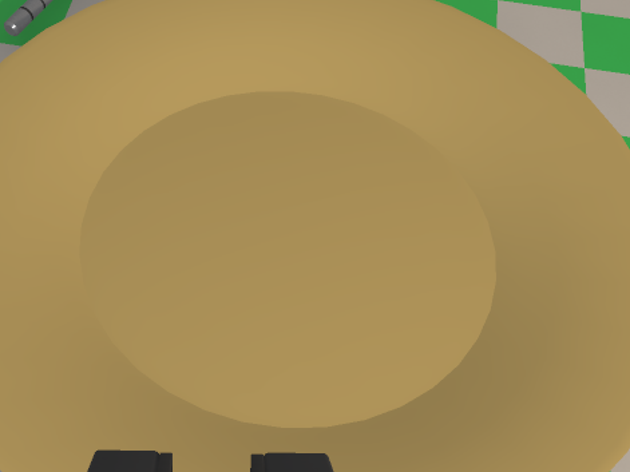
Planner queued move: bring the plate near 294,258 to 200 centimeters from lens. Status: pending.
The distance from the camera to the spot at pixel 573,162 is 31.5 centimeters.
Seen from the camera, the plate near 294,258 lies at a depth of 29.5 centimeters.
